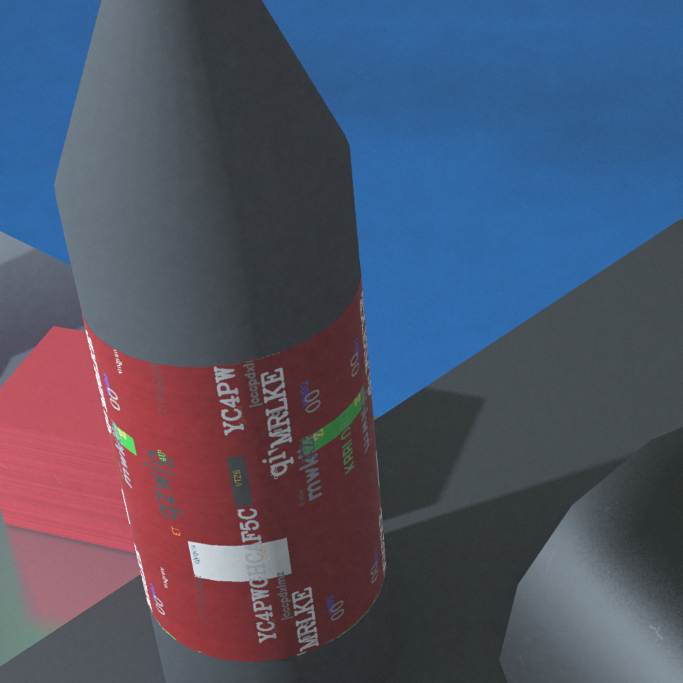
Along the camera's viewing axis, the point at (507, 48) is 2264 millimeters out.
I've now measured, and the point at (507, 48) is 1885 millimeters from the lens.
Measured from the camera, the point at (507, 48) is 1885 millimeters away.
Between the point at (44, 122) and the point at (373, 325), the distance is 611 millimeters.
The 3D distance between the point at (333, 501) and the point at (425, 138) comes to 1402 millimeters.
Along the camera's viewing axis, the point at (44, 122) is 1823 millimeters out.
